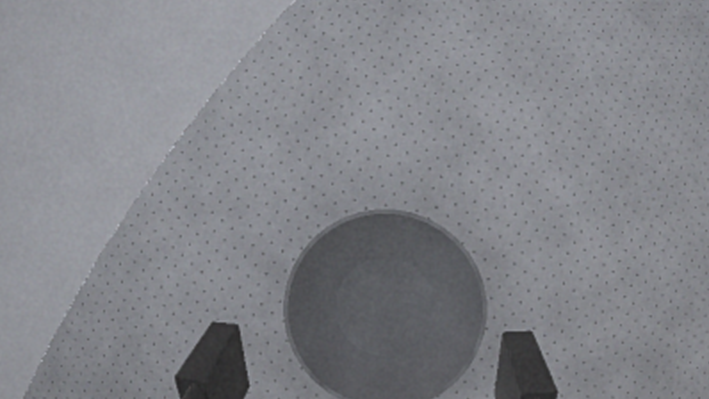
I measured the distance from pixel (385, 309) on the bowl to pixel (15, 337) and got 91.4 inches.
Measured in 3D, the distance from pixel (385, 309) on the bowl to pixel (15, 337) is 91.4 inches.
